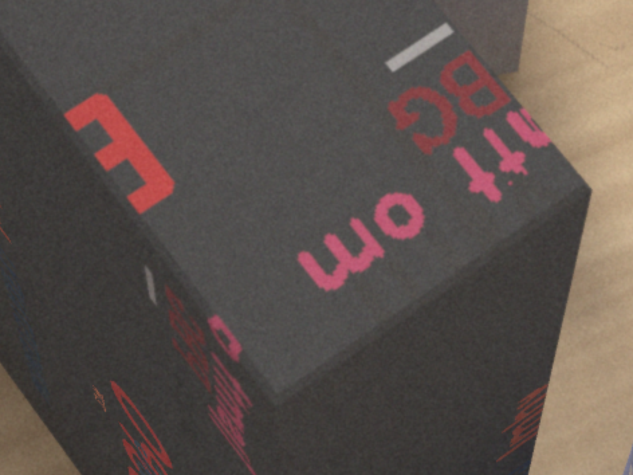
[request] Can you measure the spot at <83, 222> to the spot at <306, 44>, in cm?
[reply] 3.6 cm
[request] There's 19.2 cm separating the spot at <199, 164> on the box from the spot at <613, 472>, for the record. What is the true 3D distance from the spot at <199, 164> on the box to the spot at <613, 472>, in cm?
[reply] 19.2 cm
